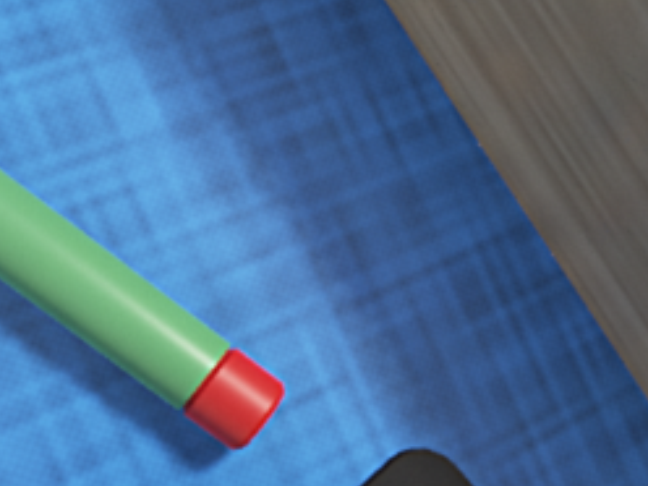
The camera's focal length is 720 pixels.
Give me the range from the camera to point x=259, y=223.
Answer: Its depth is about 12cm.
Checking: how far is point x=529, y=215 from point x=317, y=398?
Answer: About 5cm.
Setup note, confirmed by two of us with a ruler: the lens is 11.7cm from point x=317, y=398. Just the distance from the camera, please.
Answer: It's 11.7cm away.
